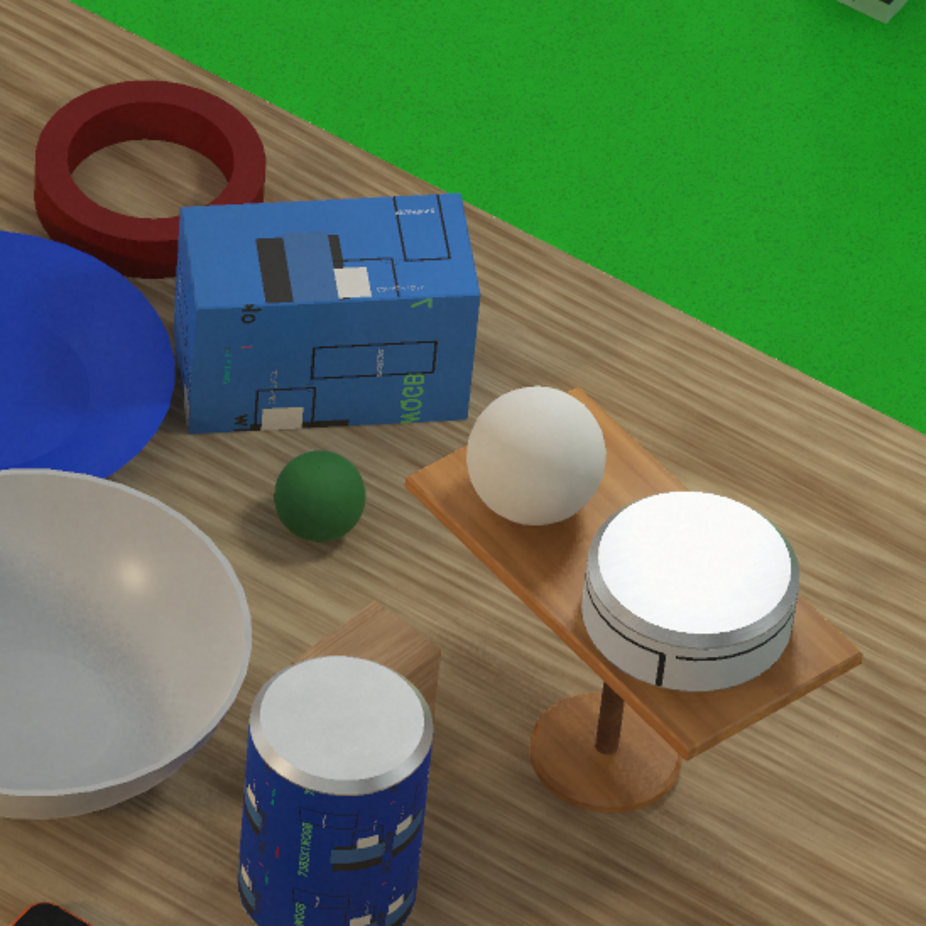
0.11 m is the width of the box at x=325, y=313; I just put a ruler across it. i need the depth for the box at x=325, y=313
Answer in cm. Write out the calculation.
Actual size = 11.0 cm (your figure)
Endpoints: (175, 321), (479, 305)
Size in the image = √((479 − 175)² + (321 − 305)²) = 304 px
Focal length ≈ 6470 px
Distance = focal length × actual size ÷ size in the image = 6470 × 11.0 ÷ 304 = 234.1 cm
